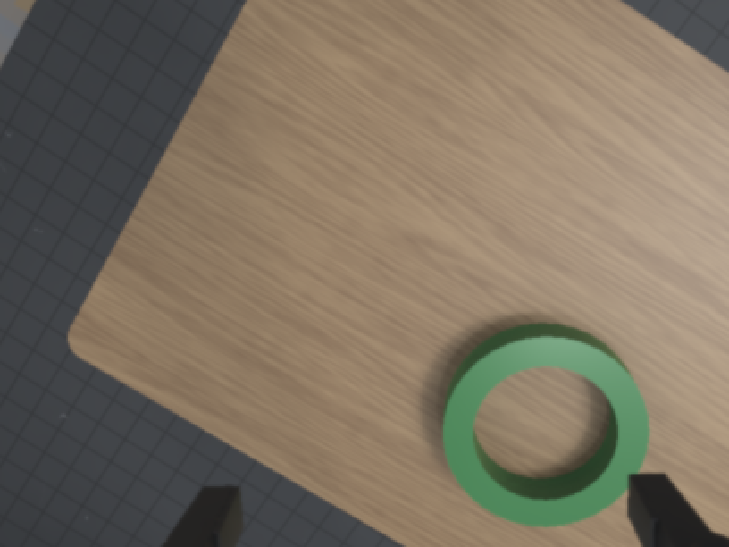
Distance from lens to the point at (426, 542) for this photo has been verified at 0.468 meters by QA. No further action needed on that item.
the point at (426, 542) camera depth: 0.468 meters
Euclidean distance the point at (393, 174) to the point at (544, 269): 0.094 meters
